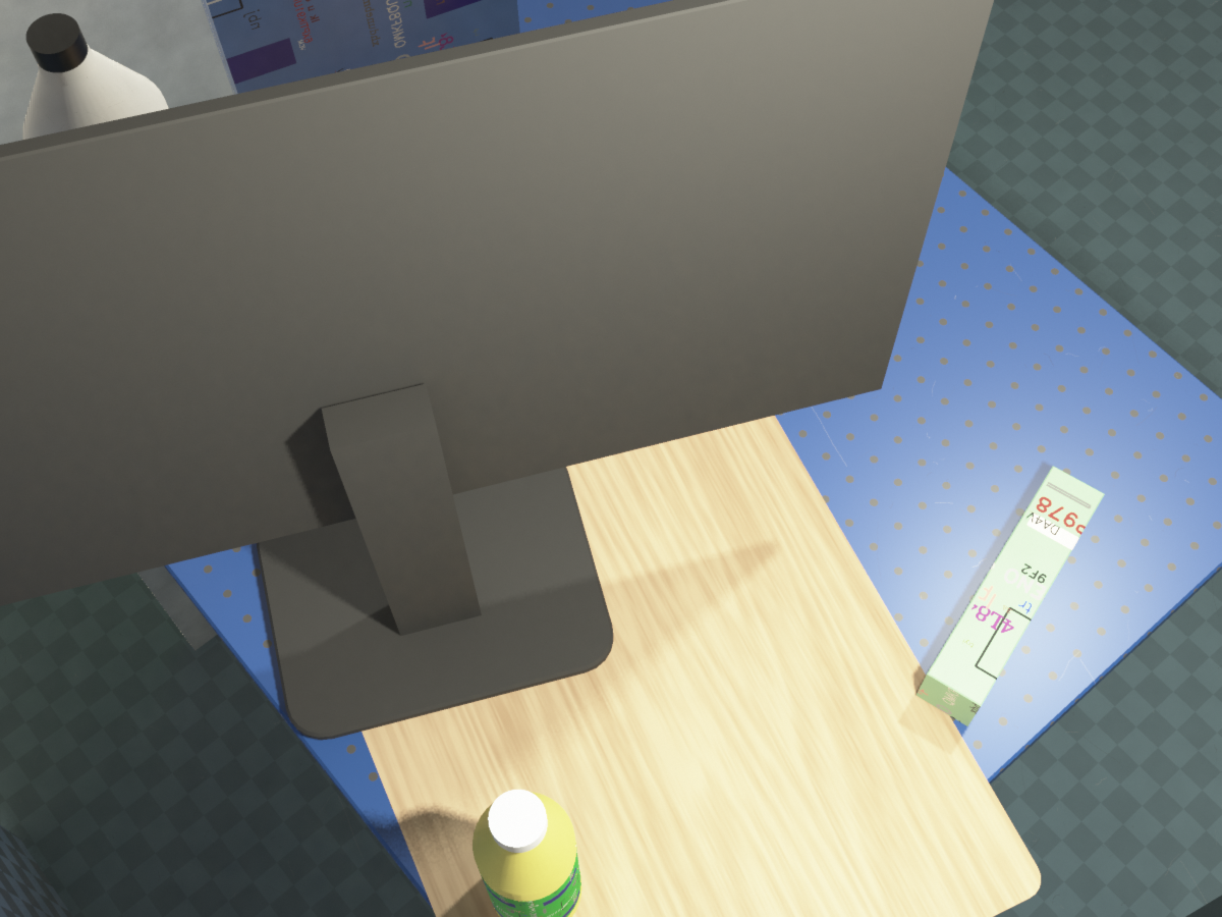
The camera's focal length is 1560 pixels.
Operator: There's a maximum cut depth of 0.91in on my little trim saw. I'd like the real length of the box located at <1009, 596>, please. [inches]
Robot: 7.1
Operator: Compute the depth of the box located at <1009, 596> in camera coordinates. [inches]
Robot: 39.5
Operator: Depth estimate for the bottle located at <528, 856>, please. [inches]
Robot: 32.4
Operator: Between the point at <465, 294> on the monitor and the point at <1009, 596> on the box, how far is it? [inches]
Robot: 17.6
